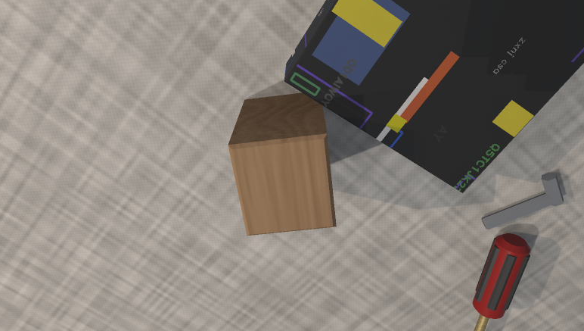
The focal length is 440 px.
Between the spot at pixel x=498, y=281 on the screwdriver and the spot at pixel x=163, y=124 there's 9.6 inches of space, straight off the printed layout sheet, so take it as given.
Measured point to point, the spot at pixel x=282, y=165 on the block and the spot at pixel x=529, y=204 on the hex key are 7.2 inches apart.
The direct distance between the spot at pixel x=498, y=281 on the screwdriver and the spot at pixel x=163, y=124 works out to 9.6 inches.
